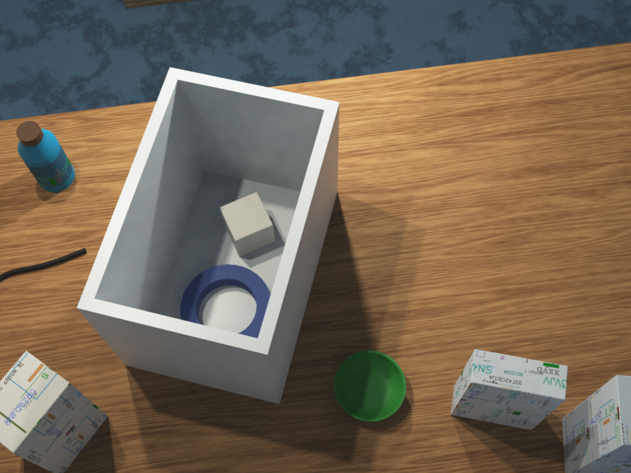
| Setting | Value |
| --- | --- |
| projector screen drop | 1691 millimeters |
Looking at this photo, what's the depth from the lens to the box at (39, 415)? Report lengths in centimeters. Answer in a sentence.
The depth at the box at (39, 415) is 85.4 cm.

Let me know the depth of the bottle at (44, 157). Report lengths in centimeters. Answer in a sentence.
The range from the camera to the bottle at (44, 157) is 106.7 cm.

